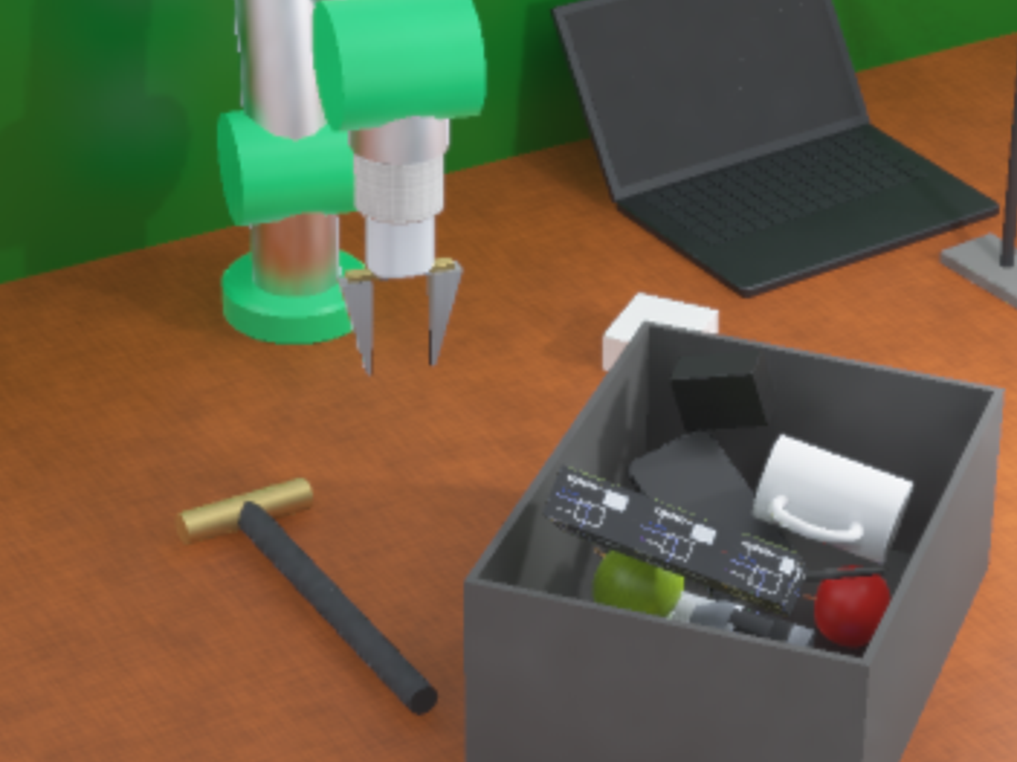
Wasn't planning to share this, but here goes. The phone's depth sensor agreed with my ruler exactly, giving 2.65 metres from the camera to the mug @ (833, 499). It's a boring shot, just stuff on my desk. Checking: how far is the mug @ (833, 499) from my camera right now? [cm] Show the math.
Depth = 265.0 cm (your figure)
So the depth is 265.0 cm.
